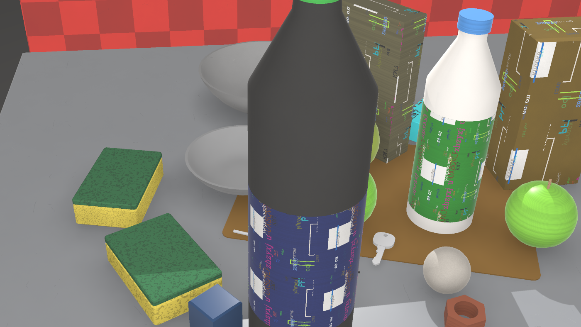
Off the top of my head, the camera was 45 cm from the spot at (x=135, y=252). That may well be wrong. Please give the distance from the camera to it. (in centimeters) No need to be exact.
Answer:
62
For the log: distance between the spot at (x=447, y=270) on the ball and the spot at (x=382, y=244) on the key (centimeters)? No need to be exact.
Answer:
9
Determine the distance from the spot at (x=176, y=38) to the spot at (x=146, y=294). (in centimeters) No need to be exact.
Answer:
68
